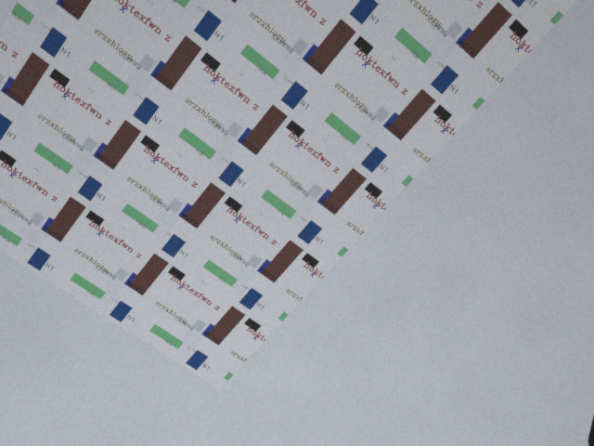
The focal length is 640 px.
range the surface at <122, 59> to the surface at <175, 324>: 6 in.
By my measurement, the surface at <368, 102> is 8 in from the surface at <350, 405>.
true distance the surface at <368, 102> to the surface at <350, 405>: 8 in.
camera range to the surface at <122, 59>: 13 in.
